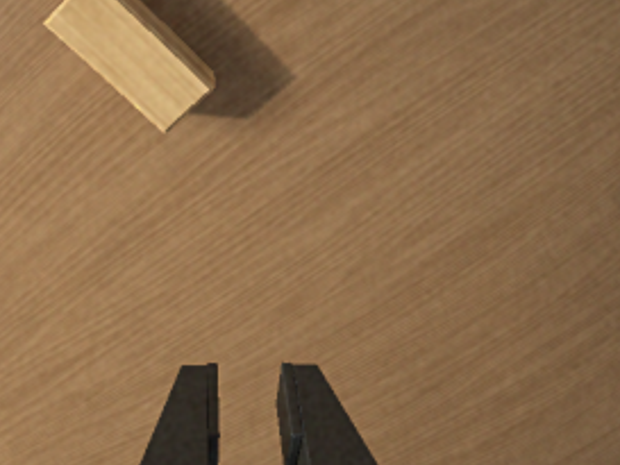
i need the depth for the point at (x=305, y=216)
roughly 266 mm
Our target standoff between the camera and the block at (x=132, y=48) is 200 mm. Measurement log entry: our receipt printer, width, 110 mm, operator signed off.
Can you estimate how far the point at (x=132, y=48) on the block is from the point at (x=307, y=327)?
roughly 164 mm
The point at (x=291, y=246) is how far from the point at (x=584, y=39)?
roughly 166 mm
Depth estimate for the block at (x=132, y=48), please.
roughly 191 mm
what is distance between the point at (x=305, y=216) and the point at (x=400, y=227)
roughly 46 mm
